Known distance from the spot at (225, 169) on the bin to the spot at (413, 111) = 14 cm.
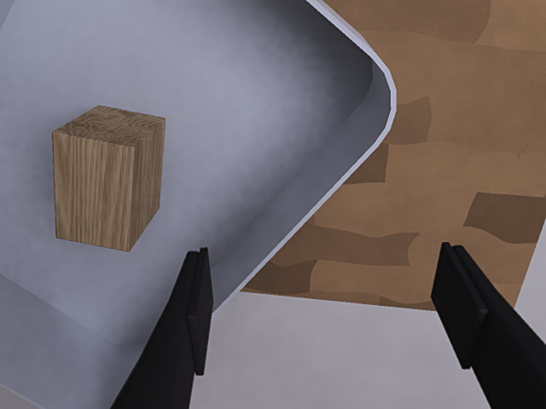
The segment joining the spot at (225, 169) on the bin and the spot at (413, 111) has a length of 14 cm.
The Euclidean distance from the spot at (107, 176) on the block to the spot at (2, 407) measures 36.1 cm.
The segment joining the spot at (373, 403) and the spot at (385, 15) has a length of 34.3 cm.
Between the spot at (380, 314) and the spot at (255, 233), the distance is 14.1 cm.
